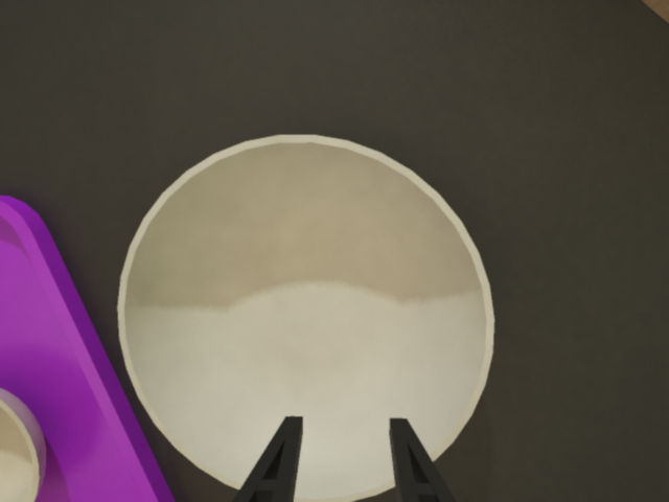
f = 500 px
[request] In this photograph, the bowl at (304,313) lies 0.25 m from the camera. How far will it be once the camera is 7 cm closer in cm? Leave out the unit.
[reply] 18
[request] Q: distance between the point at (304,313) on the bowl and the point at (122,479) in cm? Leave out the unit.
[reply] 14.3
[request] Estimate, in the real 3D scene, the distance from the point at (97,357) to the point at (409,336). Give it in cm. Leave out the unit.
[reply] 16.4
